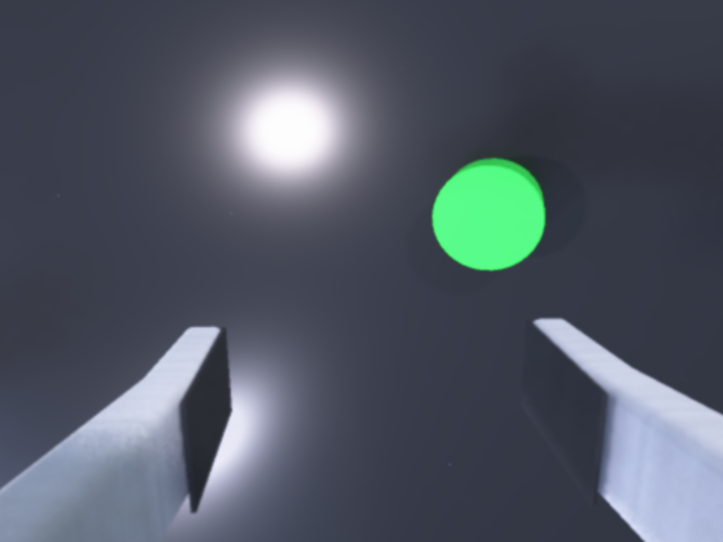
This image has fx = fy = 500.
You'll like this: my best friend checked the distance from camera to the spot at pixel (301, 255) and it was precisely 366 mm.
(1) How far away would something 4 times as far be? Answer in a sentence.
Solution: That would be 1464 mm.
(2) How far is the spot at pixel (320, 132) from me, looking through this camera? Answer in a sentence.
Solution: The depth is 331 mm.
